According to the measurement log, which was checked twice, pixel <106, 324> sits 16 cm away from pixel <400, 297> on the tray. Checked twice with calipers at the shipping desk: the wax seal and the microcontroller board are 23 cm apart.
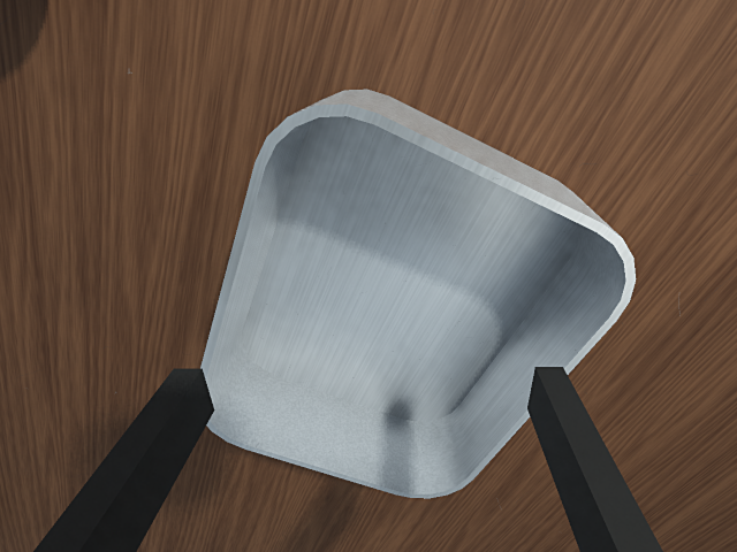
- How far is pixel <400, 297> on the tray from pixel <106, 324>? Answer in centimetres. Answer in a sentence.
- The direct distance between pixel <400, 297> on the tray and pixel <106, 324> works out to 16 cm.
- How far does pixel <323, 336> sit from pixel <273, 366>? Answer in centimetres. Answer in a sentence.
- The segment joining pixel <273, 366> and pixel <323, 336> has a length of 3.7 cm.
